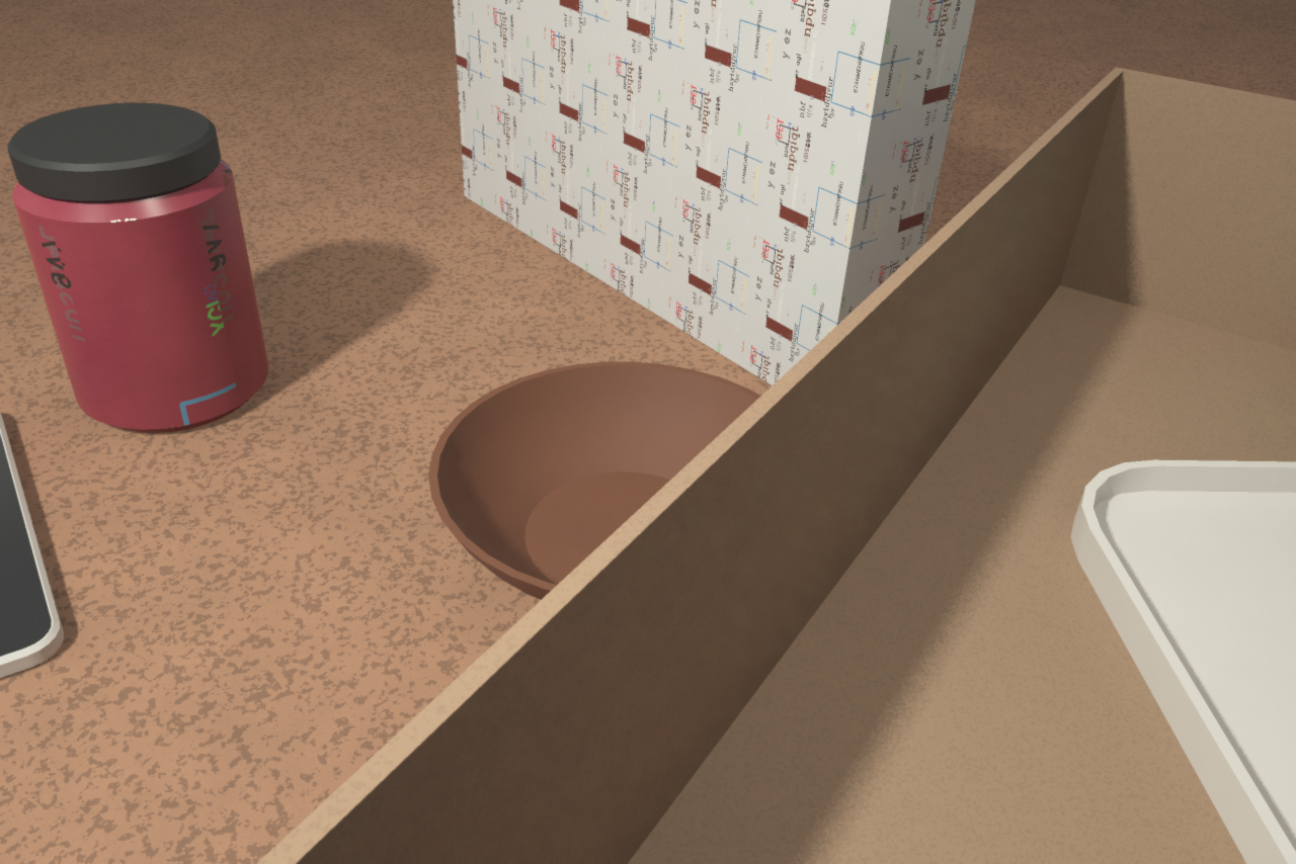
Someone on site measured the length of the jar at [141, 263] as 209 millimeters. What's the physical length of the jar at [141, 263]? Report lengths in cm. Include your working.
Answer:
Actual size = 20.9 cm (your figure)
No estimate is needed, so the answer is 20.9 cm.
